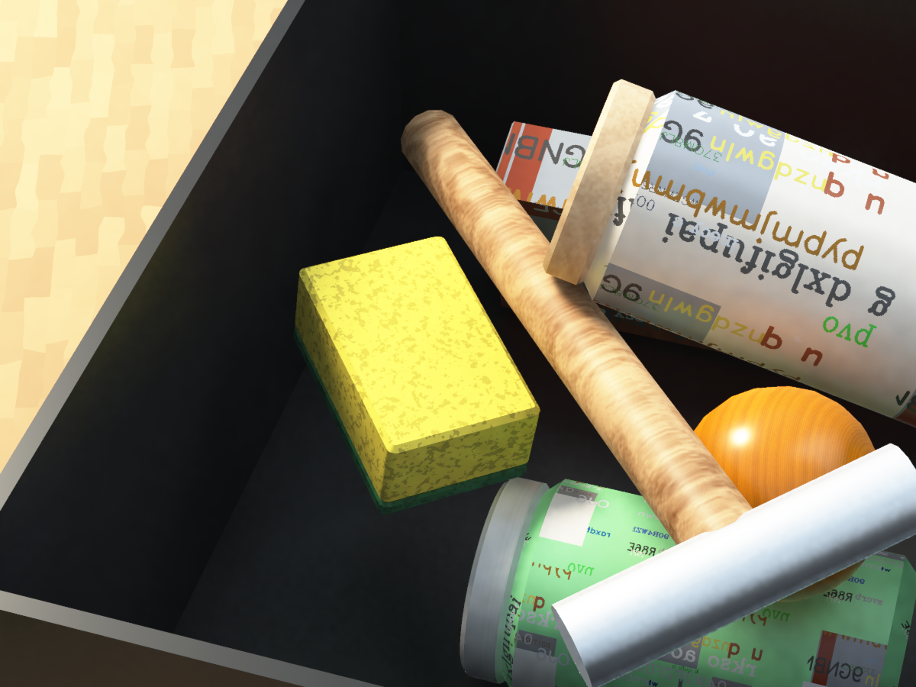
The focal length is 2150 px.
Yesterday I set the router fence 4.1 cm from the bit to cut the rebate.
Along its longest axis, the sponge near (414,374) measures 9.2 cm.
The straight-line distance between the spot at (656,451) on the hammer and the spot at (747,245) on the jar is 7.9 cm.
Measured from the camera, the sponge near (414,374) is 72.7 cm away.
